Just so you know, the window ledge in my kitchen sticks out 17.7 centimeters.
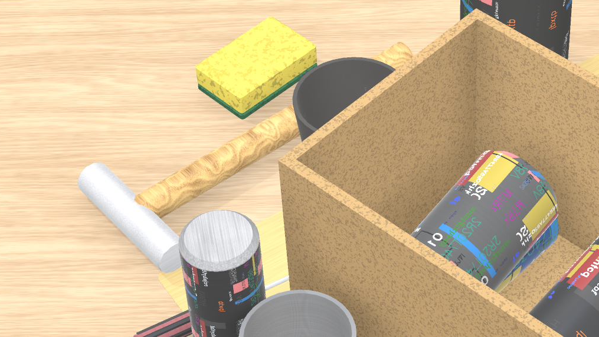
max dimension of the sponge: 9.1 centimeters
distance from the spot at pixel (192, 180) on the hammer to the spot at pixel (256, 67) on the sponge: 12.9 centimeters
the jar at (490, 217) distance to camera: 114.2 centimeters
